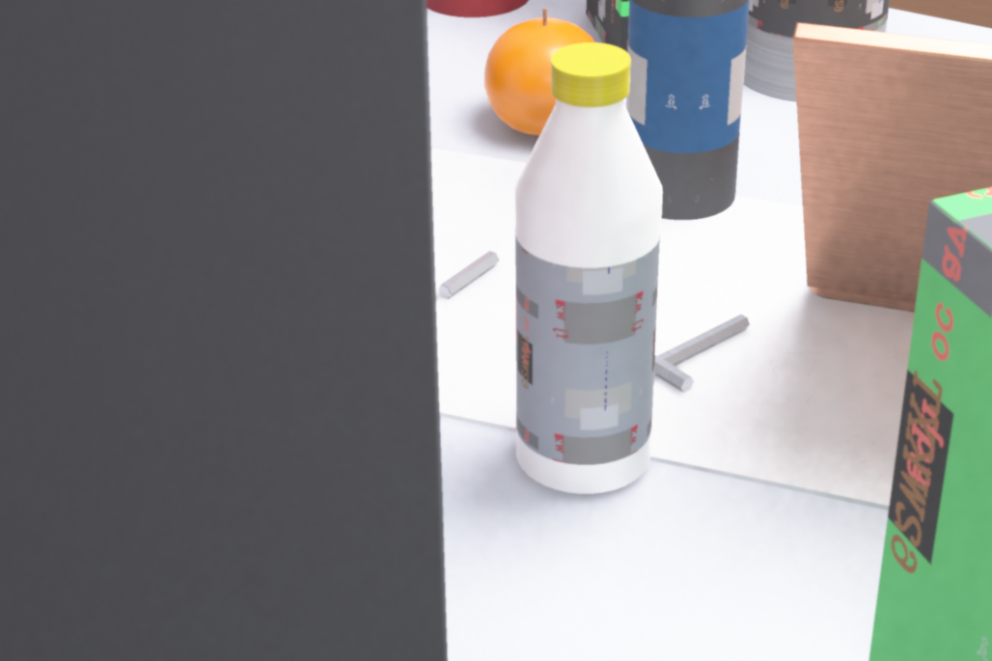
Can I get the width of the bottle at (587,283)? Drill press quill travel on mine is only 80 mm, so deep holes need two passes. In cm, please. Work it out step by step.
Distance: about 71.4 cm
Opposite edges: (515, 268), (658, 268)
Size in pixels = 658 - 515 = 143 px
Focal length: about 1800 px
Real size = distance * size in pixels / focal length = 71.4 * 143 / 1800 = 5.7 cm
